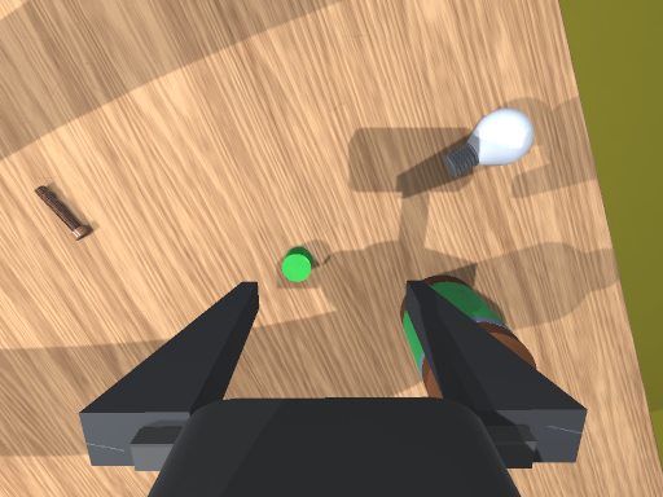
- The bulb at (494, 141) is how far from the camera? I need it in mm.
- The camera depth at the bulb at (494, 141) is 237 mm.
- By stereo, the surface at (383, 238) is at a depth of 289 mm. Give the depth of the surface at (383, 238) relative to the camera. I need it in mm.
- Seen from the camera, the surface at (383, 238) lies at a depth of 289 mm.
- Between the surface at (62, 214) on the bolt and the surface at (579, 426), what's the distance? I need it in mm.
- Between the surface at (62, 214) on the bolt and the surface at (579, 426), the distance is 324 mm.
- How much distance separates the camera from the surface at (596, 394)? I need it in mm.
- The camera depth at the surface at (596, 394) is 325 mm.
